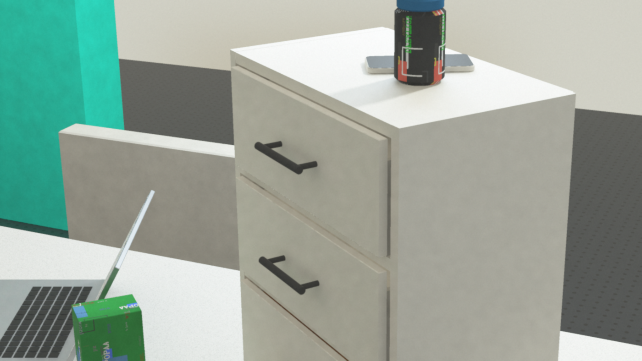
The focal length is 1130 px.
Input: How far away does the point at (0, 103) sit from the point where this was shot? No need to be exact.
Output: Somewhere near 4.5 m.
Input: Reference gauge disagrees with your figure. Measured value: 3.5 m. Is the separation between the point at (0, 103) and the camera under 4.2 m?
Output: yes
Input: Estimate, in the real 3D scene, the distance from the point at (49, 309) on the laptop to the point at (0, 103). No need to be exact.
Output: It comes to 2.1 m.
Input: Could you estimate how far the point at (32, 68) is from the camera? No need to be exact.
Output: 3.4 m from the camera.
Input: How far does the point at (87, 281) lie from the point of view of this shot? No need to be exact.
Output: 1.7 m.
